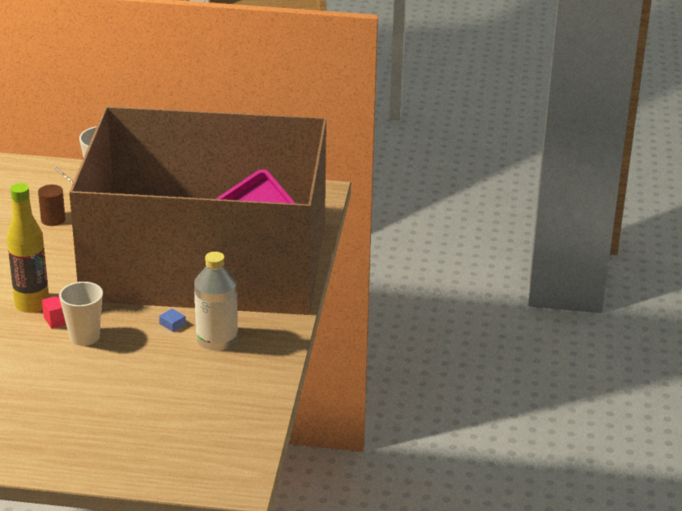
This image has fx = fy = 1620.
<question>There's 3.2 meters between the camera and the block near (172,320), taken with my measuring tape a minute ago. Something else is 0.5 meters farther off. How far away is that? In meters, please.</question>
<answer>3.7 meters.</answer>
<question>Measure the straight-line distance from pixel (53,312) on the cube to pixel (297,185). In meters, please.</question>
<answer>0.6 meters.</answer>
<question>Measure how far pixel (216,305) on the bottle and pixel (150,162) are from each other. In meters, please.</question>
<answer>0.5 meters.</answer>
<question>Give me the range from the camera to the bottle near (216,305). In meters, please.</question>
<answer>3.1 meters.</answer>
